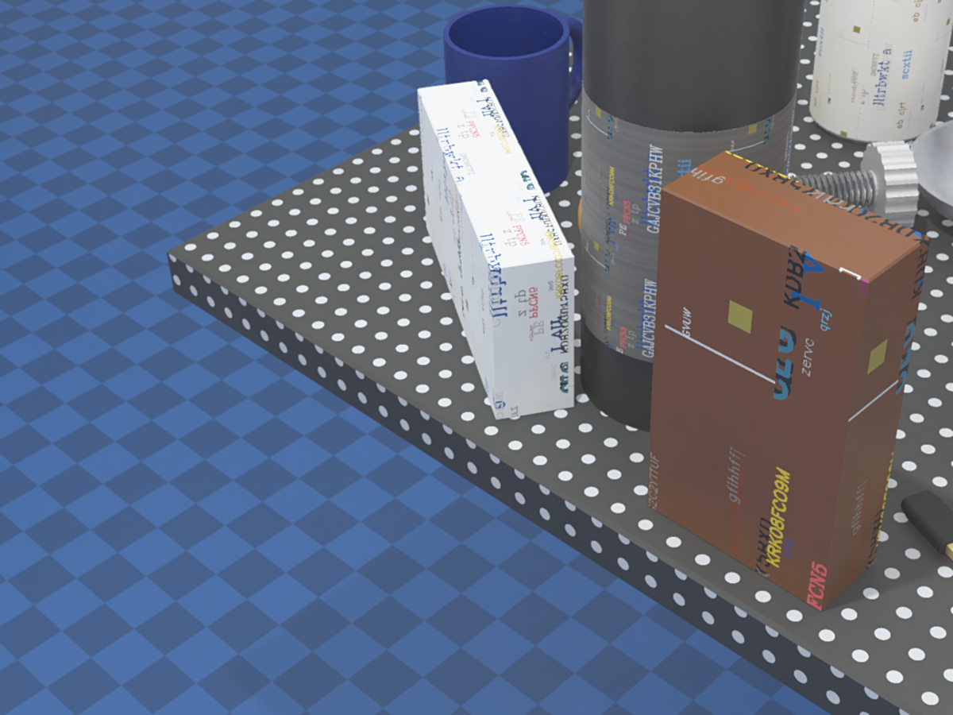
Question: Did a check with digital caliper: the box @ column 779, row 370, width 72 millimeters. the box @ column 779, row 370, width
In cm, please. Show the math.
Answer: Physical size = 7.2 cm (given)
Answer: 7.2 cm
